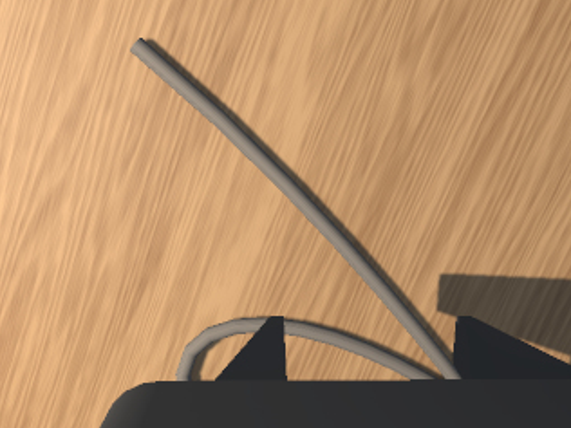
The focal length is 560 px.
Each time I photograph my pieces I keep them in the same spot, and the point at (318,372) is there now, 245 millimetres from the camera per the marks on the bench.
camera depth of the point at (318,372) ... 245 millimetres
